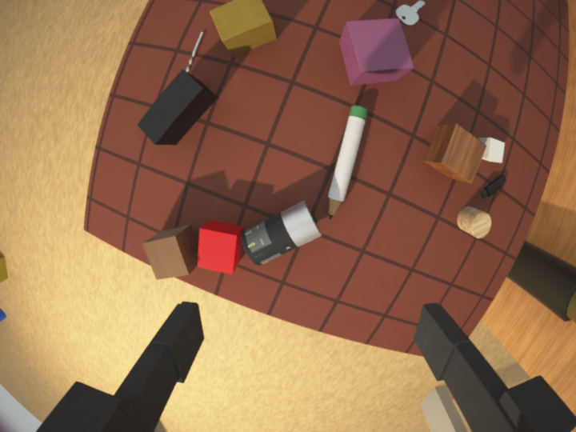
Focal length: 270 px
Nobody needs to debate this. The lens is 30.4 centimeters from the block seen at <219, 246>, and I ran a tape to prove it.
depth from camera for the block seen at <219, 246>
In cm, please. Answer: 30.4 centimeters.
